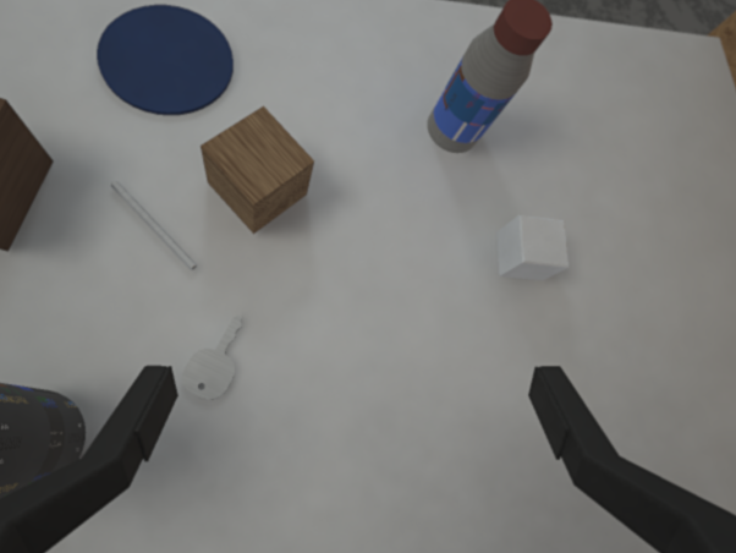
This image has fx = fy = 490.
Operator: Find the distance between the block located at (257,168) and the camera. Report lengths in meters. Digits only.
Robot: 0.283
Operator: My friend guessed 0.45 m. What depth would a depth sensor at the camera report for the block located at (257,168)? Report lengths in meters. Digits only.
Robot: 0.283
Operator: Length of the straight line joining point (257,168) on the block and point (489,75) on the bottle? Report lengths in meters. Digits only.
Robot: 0.151
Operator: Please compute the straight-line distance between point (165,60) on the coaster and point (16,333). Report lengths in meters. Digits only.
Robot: 0.201
